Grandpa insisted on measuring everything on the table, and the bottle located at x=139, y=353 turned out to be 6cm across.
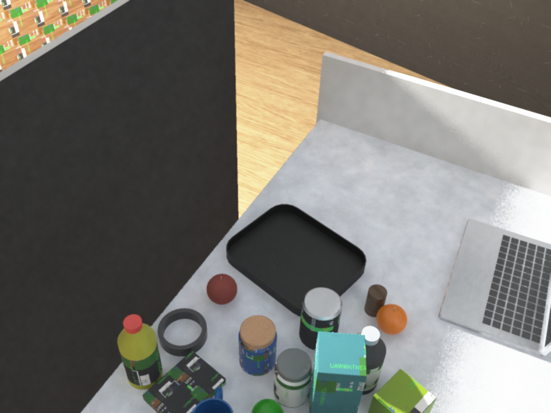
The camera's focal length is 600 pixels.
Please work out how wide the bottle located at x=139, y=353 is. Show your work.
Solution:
True size ≈ 6.0 cm (given)
No estimate is needed, so the answer is 6.0 cm.
